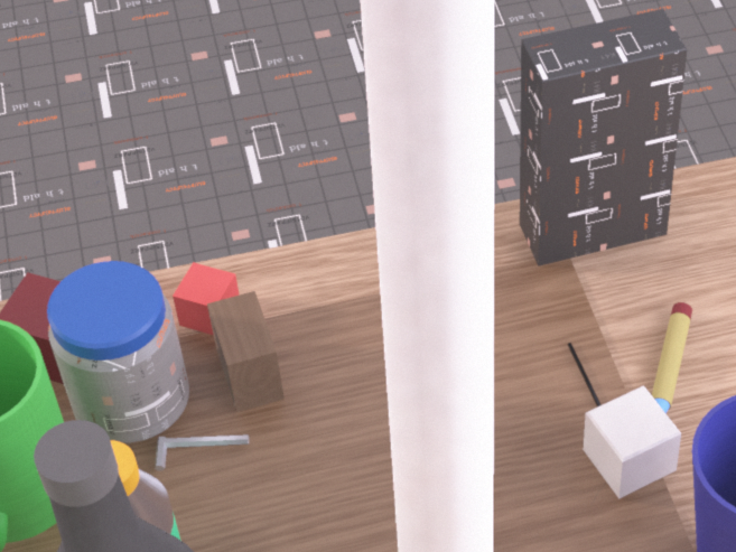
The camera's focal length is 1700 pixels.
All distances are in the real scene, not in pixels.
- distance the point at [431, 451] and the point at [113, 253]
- About 1643 millimetres apart.
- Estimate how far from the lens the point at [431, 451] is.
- Depth: 637 millimetres.
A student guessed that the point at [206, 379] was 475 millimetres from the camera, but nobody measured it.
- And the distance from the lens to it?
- Maybe 1082 millimetres.
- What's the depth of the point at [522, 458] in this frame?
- The camera is 1027 millimetres from the point at [522, 458].
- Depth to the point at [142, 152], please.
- Depth: 2358 millimetres.
